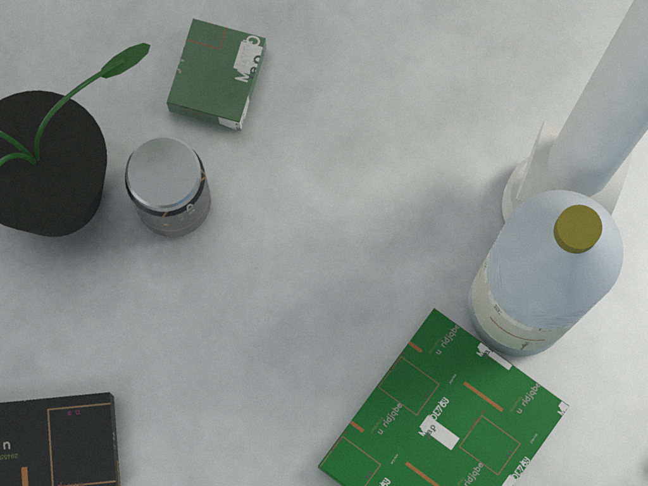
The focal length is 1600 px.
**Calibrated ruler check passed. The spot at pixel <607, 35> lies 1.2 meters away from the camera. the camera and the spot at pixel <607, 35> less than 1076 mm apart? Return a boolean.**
False

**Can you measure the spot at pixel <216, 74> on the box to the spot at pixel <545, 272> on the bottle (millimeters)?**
Approx. 342 mm.

